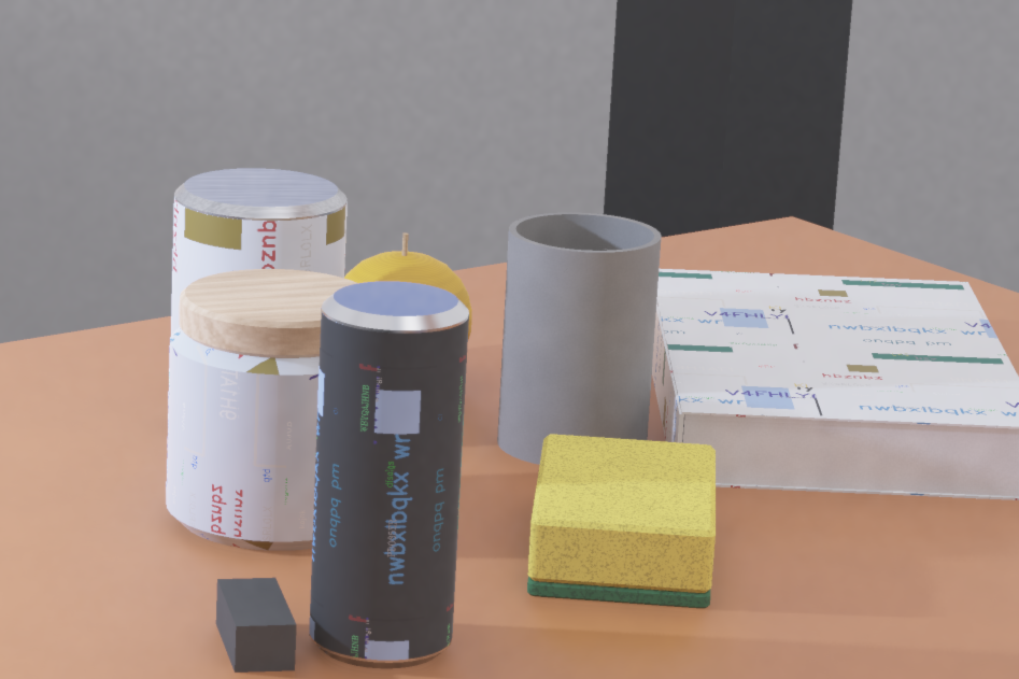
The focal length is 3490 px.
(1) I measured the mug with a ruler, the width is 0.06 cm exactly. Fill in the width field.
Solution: About 0.06 m, going by the photo. Is 0.06 cm a typo?
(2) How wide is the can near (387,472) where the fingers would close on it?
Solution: About 0.05 m.
